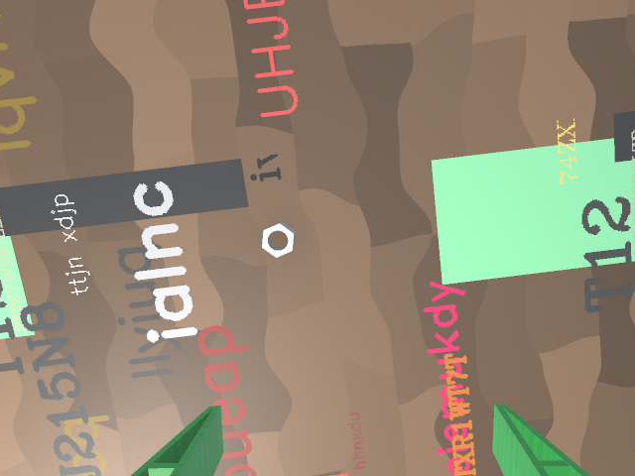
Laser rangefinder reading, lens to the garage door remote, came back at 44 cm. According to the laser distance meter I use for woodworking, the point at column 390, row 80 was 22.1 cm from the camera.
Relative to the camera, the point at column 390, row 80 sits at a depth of 22.1 cm.
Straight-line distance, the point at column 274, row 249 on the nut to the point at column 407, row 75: 11.4 cm.
